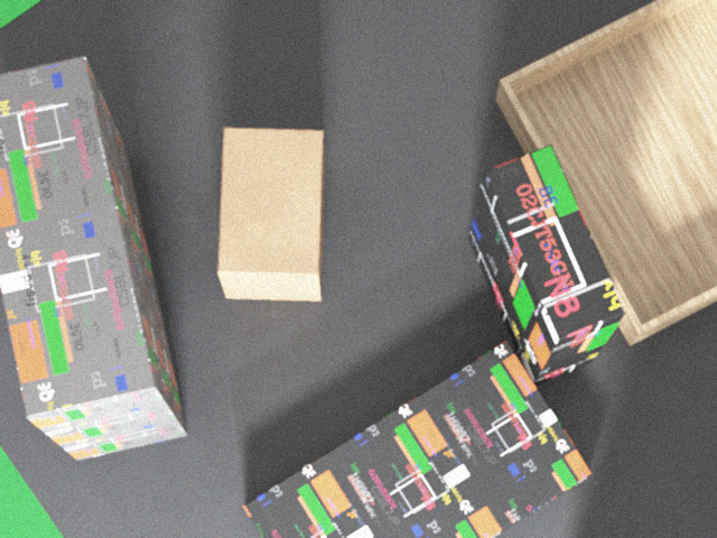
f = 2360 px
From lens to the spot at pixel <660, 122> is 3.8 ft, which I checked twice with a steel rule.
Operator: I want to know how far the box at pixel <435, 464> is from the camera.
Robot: 3.6 ft
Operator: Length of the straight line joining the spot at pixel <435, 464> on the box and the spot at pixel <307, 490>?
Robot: 0.2 ft
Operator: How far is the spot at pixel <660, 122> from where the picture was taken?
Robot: 3.8 ft
